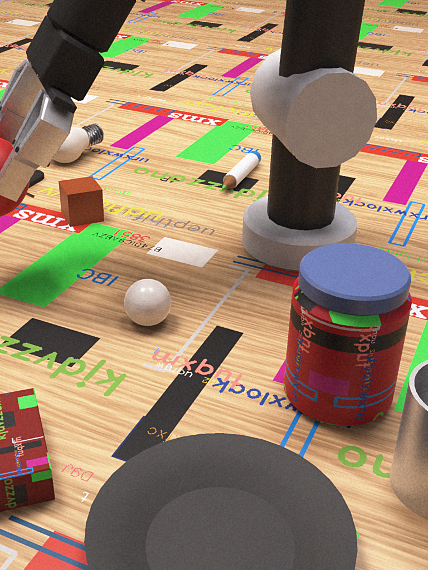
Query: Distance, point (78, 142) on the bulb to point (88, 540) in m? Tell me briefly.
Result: Straight line: 0.592 m.
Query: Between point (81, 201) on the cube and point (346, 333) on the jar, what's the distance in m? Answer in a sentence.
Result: The distance is about 0.386 m.
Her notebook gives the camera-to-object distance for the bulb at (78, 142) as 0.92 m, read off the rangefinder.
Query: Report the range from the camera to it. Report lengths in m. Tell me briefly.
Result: Using the given value, 0.92 m.
